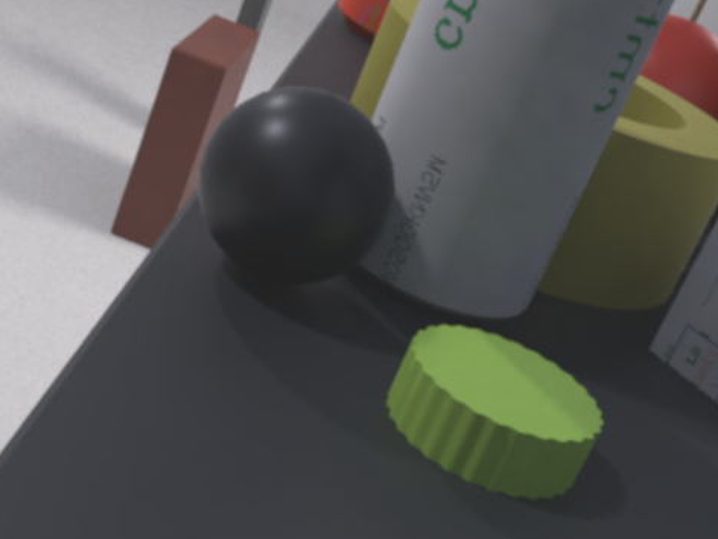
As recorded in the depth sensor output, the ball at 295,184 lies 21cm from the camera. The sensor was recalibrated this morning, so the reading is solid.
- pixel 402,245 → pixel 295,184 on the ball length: 3.4cm
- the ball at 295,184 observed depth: 21cm
